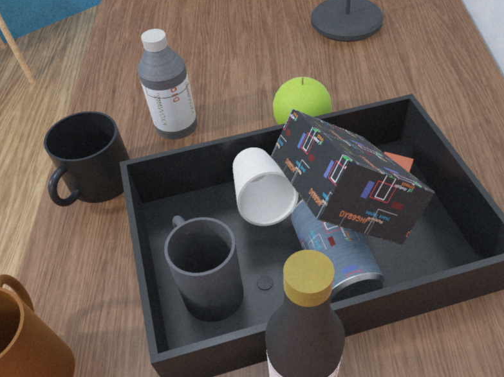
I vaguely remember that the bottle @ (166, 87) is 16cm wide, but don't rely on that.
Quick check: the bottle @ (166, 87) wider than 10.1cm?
No.
